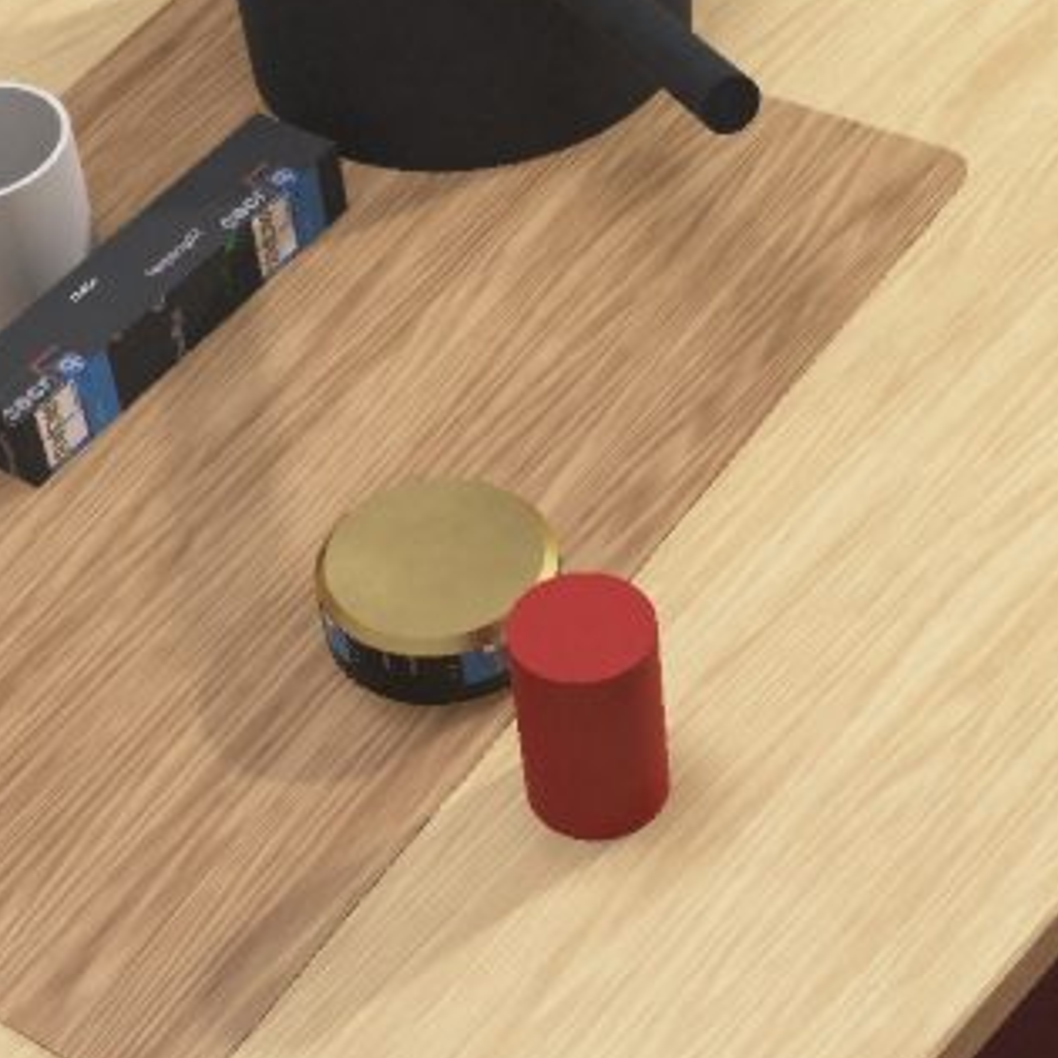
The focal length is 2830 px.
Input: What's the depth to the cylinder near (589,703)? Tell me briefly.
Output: The cylinder near (589,703) has a depth from the camera of 34.7 inches.
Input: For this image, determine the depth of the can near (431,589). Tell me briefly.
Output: In camera coordinates, the can near (431,589) has a depth of 38.3 inches.
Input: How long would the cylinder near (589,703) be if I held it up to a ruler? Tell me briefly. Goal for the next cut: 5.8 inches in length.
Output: The span of the cylinder near (589,703) along its longest direction is 3.5 inches.
